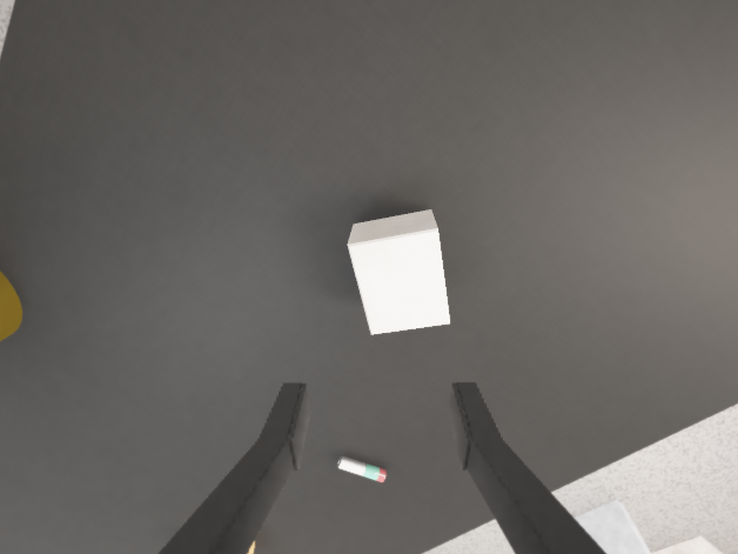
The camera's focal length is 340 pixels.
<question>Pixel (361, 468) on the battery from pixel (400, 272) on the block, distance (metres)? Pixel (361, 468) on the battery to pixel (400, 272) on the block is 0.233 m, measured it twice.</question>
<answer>0.233 m</answer>
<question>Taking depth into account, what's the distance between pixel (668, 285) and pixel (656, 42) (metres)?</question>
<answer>around 0.15 m</answer>
